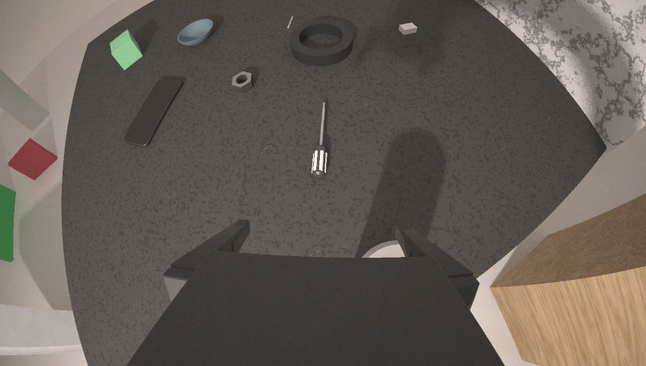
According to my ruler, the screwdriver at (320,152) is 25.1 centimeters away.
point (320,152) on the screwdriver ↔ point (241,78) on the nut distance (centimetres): 14.8
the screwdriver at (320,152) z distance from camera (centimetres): 25.1
